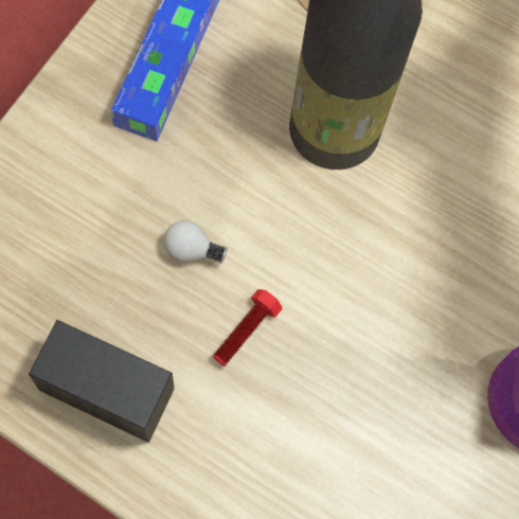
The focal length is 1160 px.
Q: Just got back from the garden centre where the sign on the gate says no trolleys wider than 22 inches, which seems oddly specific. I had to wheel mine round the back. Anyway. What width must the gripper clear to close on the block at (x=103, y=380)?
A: 2.3 inches
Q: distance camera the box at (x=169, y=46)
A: 43.8 inches
